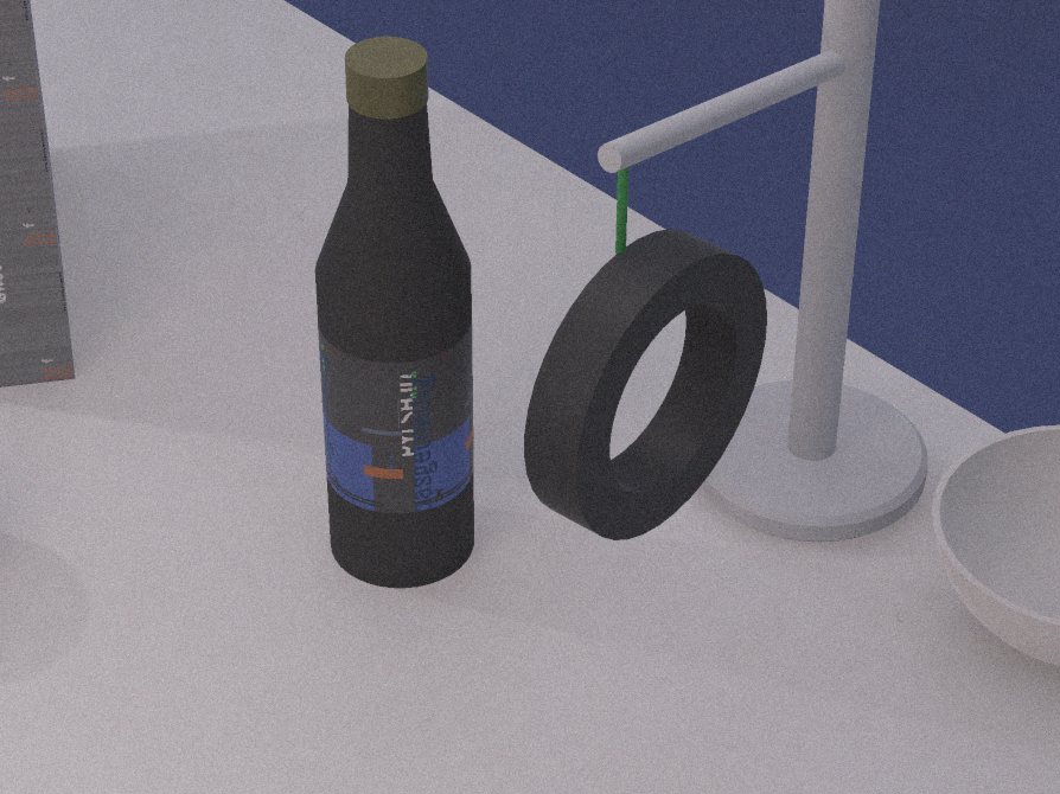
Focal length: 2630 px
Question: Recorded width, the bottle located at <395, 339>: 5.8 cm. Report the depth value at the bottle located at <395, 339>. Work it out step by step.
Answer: Physical size ≈ 5.8 cm (from the question)
Edges: (318, 313), (471, 311)
Size in the image = √((471 − 318)² + (313 − 311)²) = 153 px
Depth = focal length × physical size / size in the image = 2630 × 5.8 / 153 = 99.7 cm
